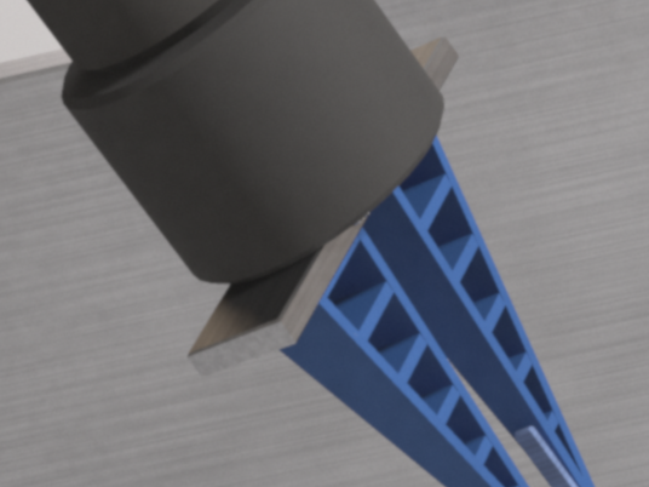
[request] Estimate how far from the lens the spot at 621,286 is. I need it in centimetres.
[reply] 84.7 cm
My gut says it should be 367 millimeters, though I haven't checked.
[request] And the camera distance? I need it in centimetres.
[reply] 84.7 cm
